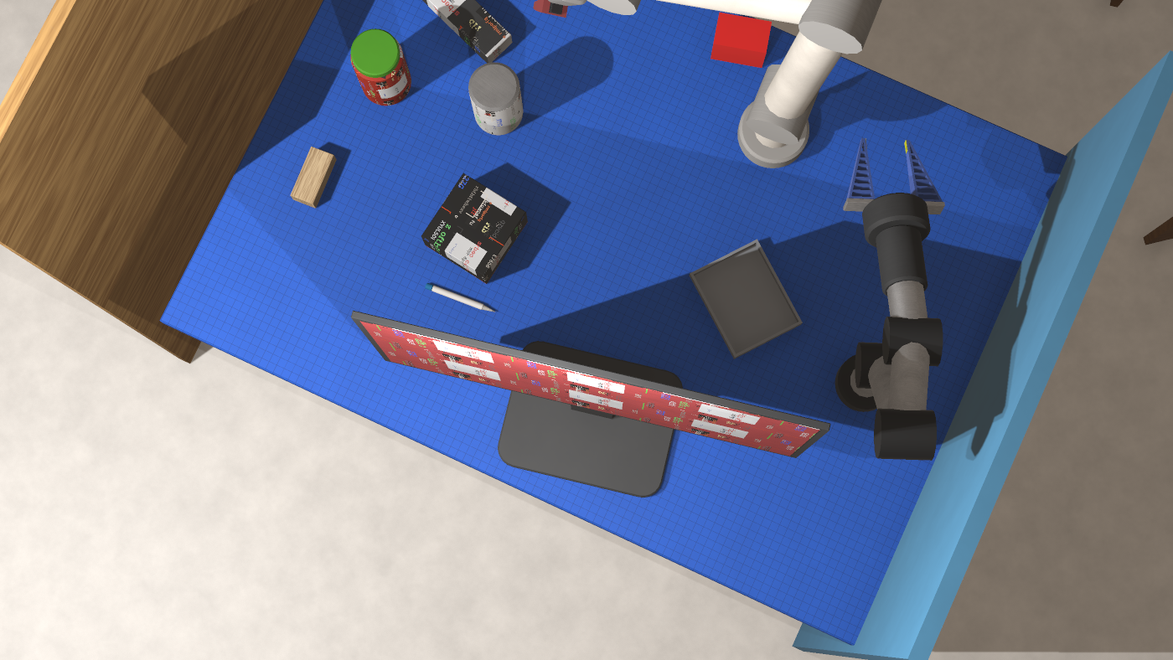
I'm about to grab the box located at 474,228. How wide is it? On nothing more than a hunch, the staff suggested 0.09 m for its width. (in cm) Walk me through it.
Depth ≈ 236.9 cm
Endpoints: (441, 206), (508, 249)
Apparent span = sqrt((508 - 441)^2 + (249 - 206)^2) = 80 px
Focal length ≈ 1820 px
Real span = depth * apparent span / focal length = 236.9 * 80 / 1820 = 10.4 cm
